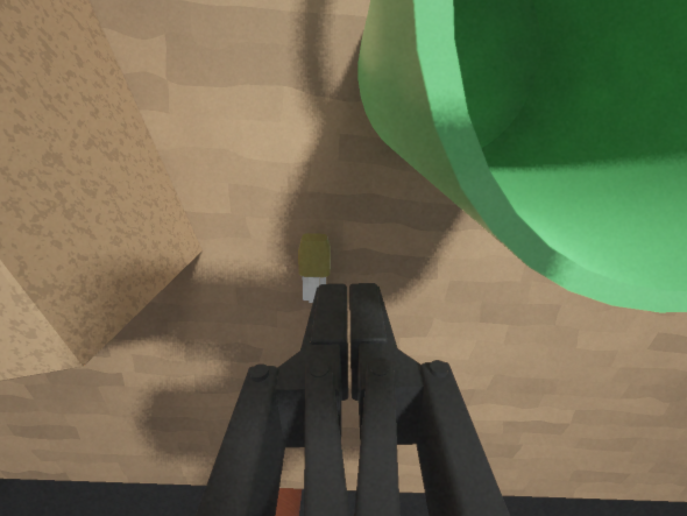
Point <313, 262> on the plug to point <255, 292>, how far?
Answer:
approximately 4.3 cm
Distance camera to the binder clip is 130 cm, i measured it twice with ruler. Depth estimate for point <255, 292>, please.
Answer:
approximately 16.7 cm
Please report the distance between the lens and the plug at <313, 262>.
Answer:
approximately 14.5 cm
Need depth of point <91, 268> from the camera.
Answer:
approximately 9.4 cm
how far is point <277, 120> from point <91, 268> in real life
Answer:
approximately 8.5 cm
